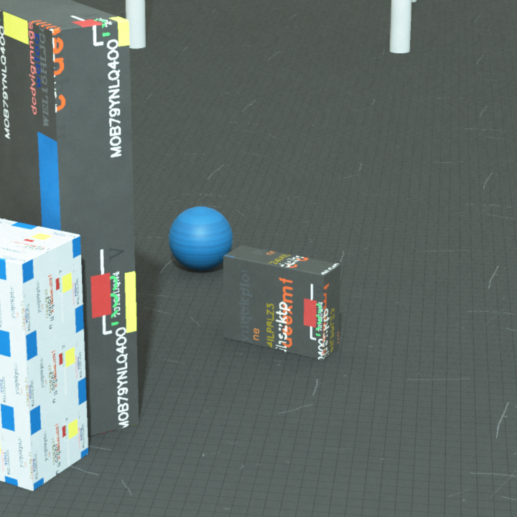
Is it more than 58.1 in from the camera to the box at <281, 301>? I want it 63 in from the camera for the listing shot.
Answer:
No
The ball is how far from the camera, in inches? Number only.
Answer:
52.5
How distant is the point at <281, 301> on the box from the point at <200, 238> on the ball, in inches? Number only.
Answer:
6.7
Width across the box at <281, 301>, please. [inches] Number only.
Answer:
3.6
